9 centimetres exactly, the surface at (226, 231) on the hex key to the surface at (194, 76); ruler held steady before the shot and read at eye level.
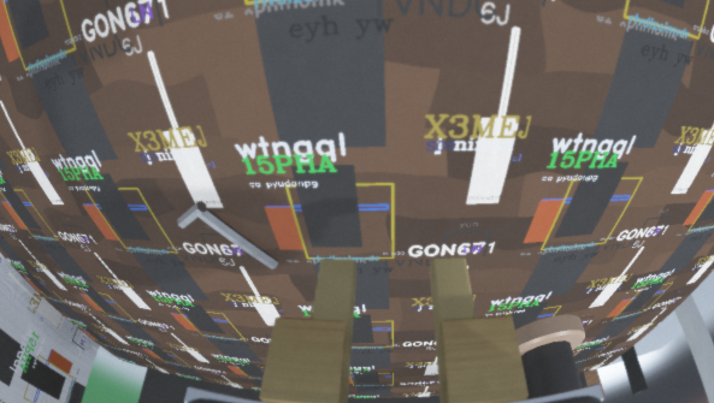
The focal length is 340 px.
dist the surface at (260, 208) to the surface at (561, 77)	16 centimetres
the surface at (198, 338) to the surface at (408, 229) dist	29 centimetres
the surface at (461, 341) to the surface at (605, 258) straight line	18 centimetres
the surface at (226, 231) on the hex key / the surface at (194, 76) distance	9 centimetres
